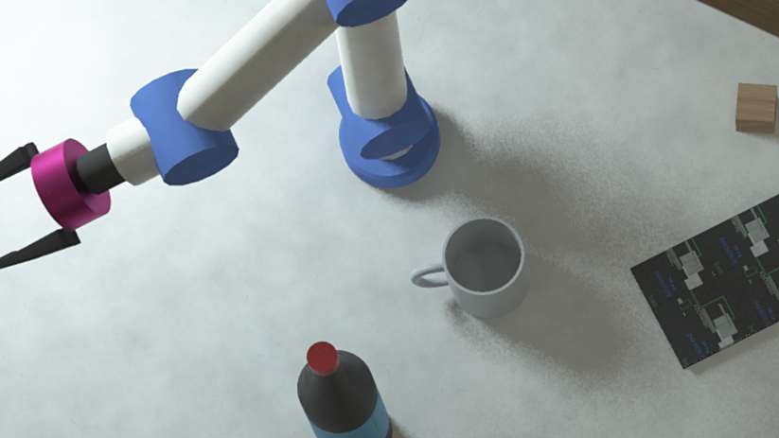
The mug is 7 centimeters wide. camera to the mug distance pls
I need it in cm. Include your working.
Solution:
Real size = 7.0 cm (as stated)
Edges: (444, 245), (528, 289)
Size in pixels = sqrt((528 - 444)**2 + (289 - 245)**2) = 95 px
Focal length ~ 4320 px
Depth = focal length * real size / size in pixels = 4320 * 7.0 / 95 = 318.3 cm
